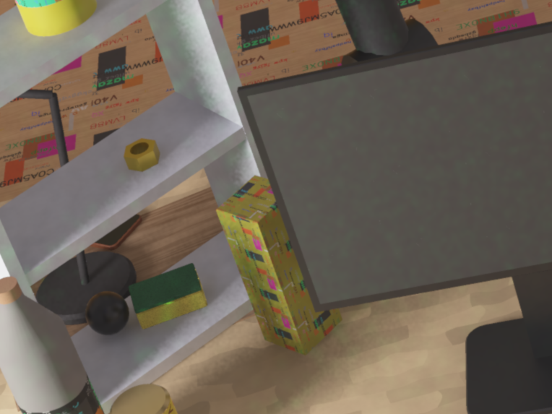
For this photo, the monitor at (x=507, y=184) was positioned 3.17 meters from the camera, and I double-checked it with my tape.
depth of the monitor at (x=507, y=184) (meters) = 3.17
